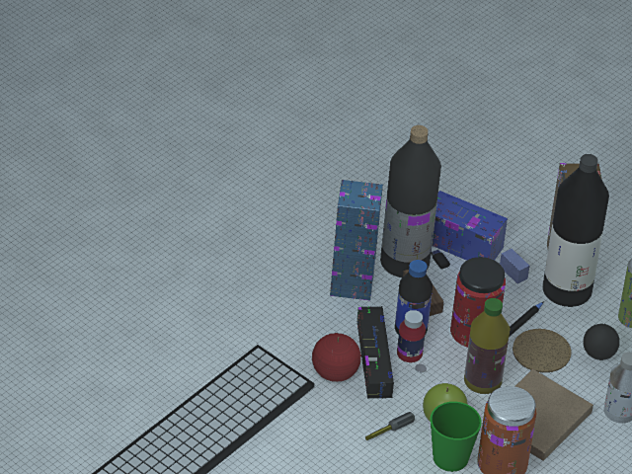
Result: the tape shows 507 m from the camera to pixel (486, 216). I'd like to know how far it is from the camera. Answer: That 507 m doesn't fit this picture. I'd estimate 507 cm.
